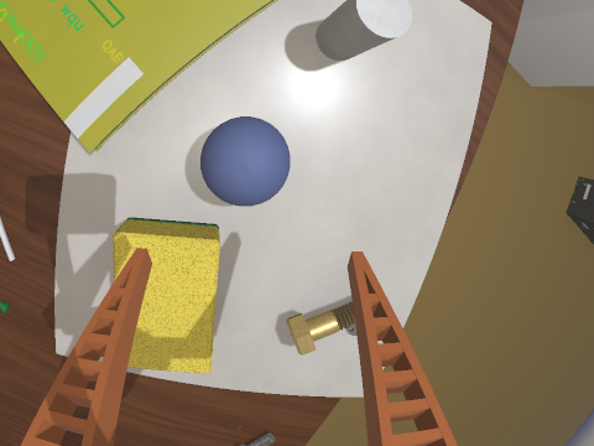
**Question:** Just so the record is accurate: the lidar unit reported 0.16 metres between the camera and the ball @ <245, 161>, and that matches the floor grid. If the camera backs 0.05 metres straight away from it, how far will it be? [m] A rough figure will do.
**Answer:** 0.21 metres

